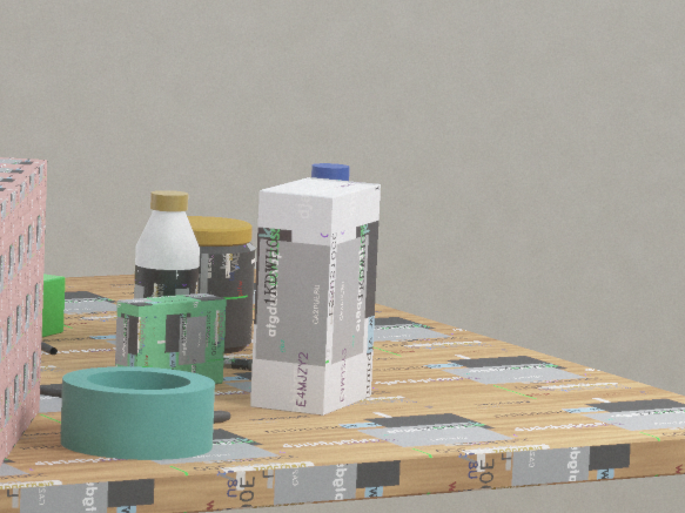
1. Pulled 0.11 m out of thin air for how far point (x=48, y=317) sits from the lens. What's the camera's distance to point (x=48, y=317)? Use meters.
Approximately 3.45 m.
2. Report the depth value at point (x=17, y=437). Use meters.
Maybe 2.98 m.
